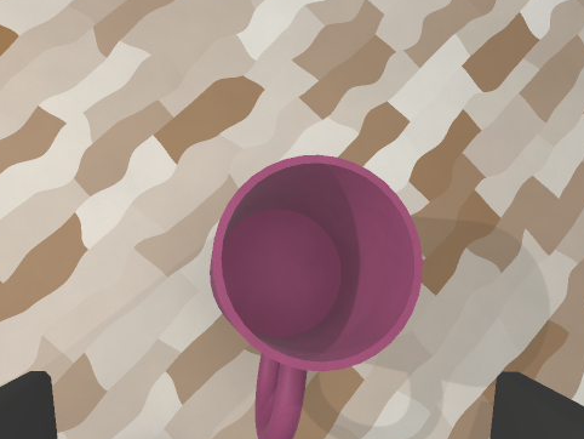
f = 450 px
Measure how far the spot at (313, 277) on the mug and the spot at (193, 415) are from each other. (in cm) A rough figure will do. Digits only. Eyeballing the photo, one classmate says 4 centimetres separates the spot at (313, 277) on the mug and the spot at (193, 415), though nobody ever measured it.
9
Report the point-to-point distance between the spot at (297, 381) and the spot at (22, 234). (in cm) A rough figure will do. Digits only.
16
